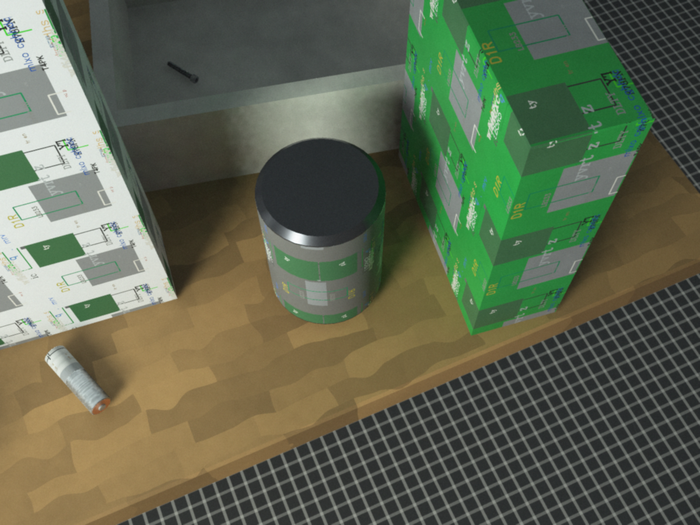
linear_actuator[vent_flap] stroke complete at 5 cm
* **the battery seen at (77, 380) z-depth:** 49 cm
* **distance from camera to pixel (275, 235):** 43 cm
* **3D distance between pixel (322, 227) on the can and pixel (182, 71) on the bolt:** 26 cm
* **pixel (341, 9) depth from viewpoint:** 66 cm
